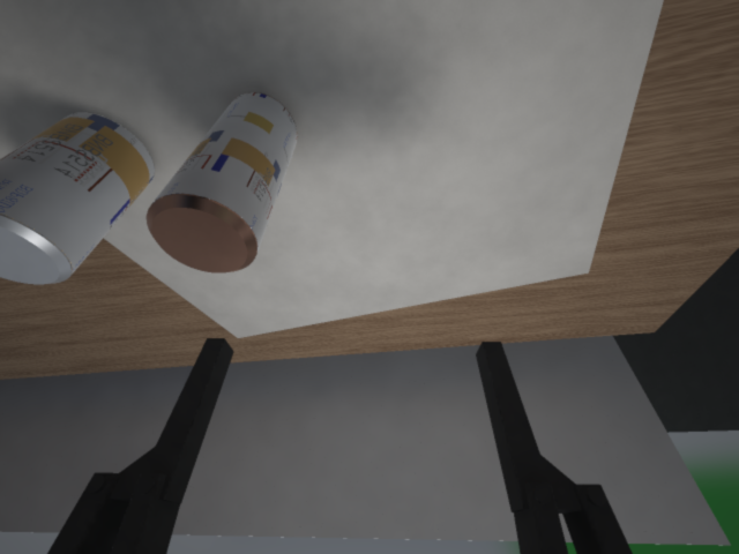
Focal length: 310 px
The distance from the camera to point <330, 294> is 409 mm.
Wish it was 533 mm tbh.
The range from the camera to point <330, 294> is 409 mm.
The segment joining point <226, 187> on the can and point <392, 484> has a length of 532 mm.
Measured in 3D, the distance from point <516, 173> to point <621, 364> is 502 mm.
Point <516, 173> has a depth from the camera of 271 mm.
